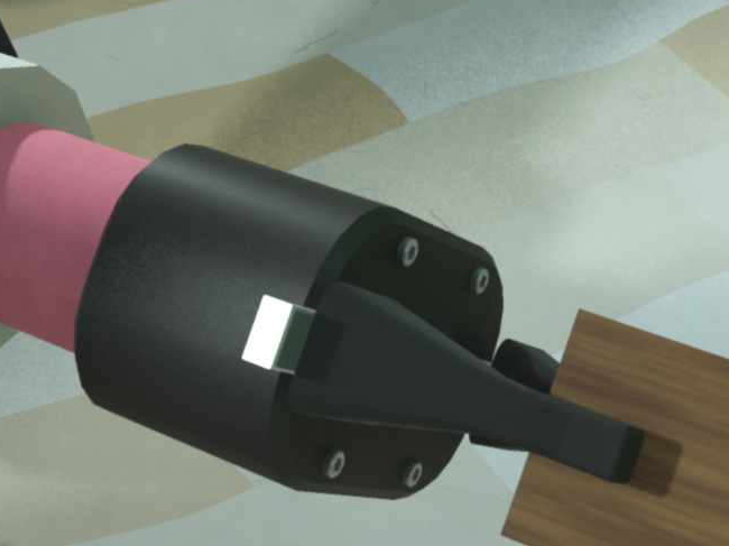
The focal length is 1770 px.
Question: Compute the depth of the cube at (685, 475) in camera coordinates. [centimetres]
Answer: 28 cm

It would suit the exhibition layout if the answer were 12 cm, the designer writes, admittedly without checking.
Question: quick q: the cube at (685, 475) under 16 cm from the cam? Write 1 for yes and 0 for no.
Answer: 0

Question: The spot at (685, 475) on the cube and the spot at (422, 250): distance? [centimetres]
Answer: 6 cm

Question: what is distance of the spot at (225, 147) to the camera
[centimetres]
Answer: 55 cm

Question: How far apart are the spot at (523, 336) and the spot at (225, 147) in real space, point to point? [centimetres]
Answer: 12 cm

